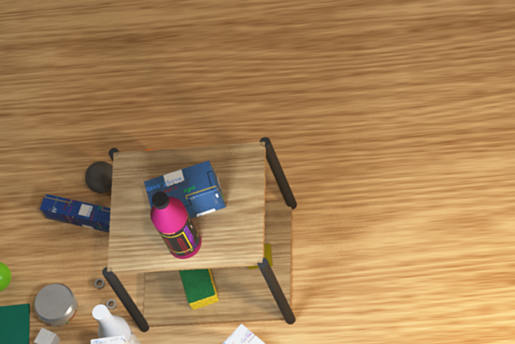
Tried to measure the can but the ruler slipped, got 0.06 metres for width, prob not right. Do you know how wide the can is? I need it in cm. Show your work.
Distance from the camera ~ 420.3 cm
Opposite edges: (39, 316), (72, 292)
Apparent size = sqrt((72 - 39)**2 + (316 - 292)**2) = 41 px
Focal length ~ 2080 px
Real size = distance from the camera * apparent size / focal length = 420.3 * 41 / 2080 = 8.3 cm
